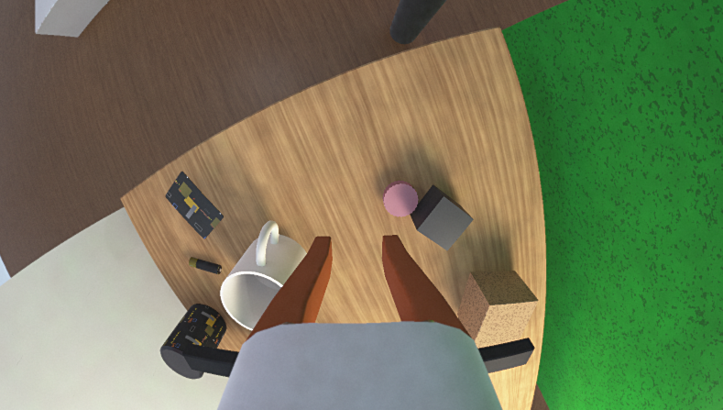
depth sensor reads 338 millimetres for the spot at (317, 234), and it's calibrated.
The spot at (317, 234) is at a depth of 338 millimetres.
